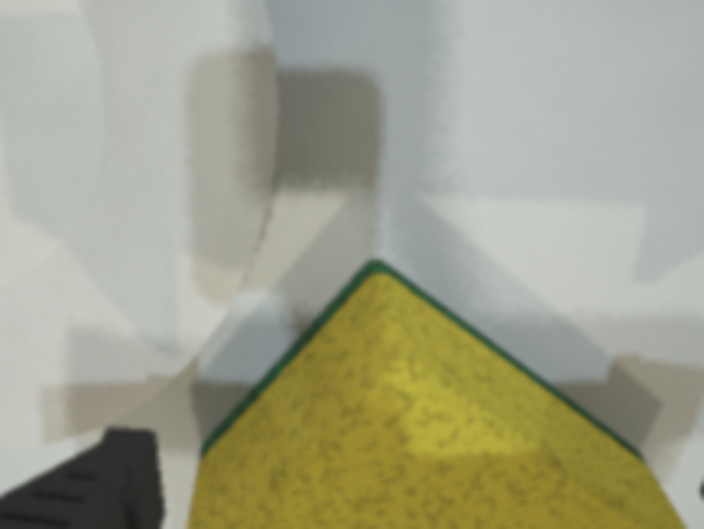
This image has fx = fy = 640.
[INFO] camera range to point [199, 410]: 14 cm
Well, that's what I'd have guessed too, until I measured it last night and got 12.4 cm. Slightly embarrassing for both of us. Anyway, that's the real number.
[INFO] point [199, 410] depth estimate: 12.4 cm
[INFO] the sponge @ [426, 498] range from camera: 9.1 cm
